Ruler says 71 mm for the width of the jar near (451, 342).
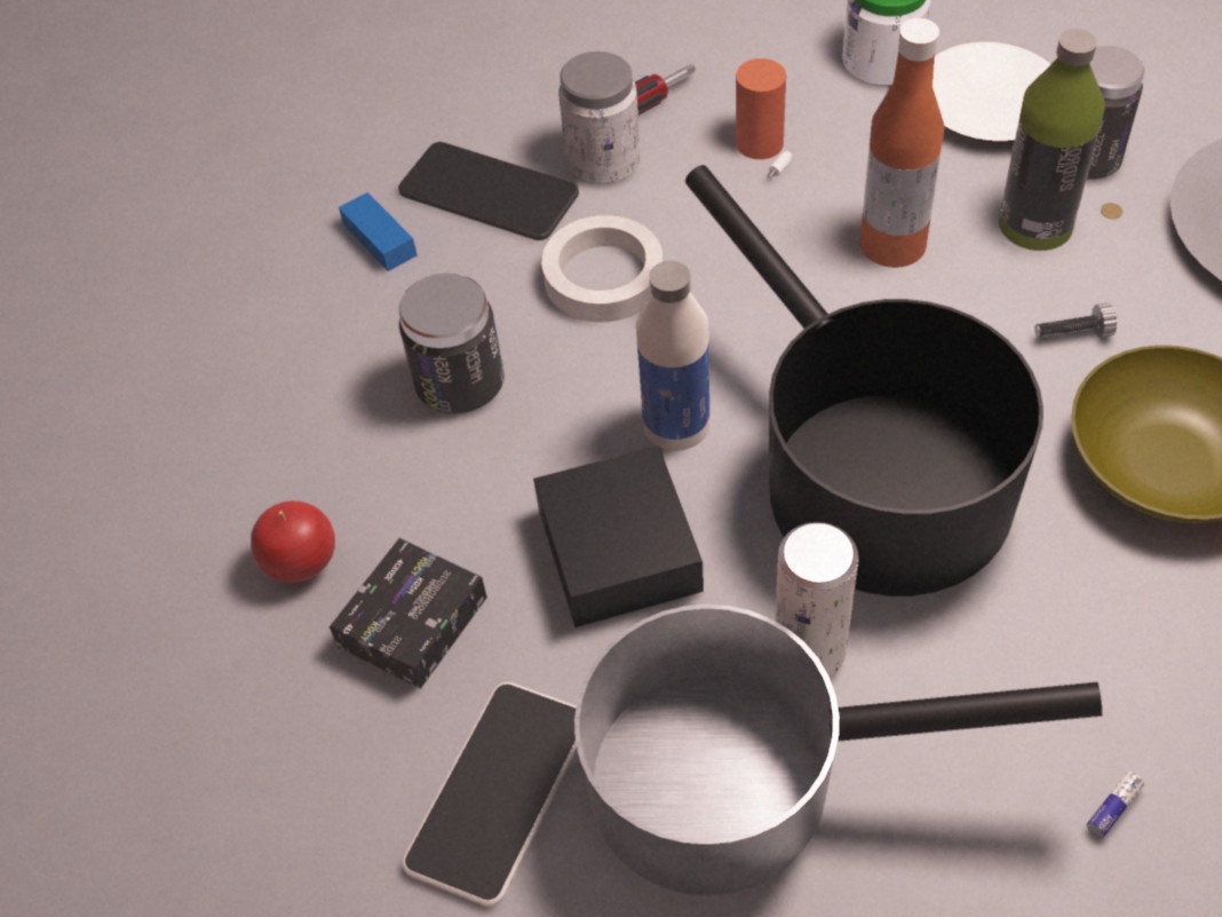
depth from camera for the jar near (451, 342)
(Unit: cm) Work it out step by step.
Physical span ≈ 7.1 cm (from the question)
Edge pixels: (406, 354), (495, 332)
Span in pixels = √((495 - 406)² + (354 - 332)²) = 92 px
Focal length ≈ 1510 px
Depth = focal length × physical span / span in pixels = 1510 × 7.1 / 92 = 116.5 cm
